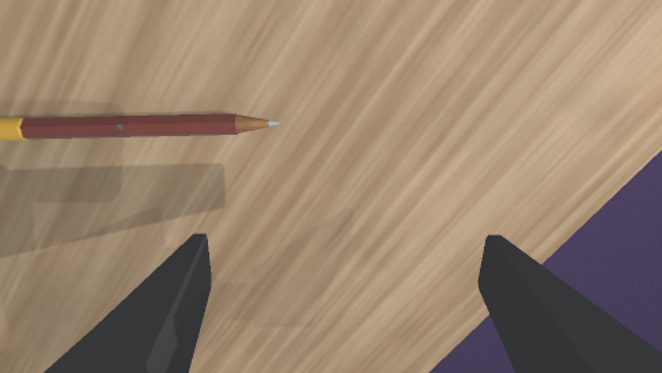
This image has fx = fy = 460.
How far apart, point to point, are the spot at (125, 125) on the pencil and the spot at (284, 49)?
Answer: I get 2.6 inches.
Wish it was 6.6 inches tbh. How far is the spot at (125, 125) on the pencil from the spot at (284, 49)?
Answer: Straight line: 2.6 inches.
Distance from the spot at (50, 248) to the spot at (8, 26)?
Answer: I get 3.7 inches.
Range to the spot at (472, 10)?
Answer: Around 6.5 inches.
